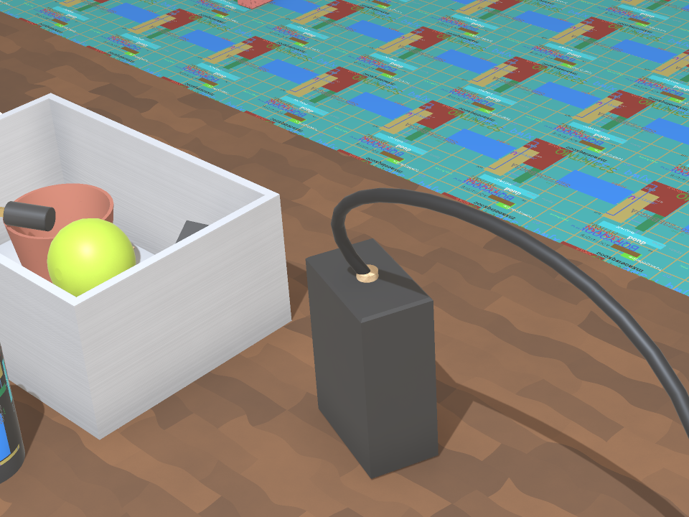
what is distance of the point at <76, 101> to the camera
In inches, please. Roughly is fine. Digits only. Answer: 62
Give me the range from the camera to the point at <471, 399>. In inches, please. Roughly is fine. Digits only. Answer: 43
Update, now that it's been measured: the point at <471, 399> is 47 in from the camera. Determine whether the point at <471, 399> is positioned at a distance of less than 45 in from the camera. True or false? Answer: false
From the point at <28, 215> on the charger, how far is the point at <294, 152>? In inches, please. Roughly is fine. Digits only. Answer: 15
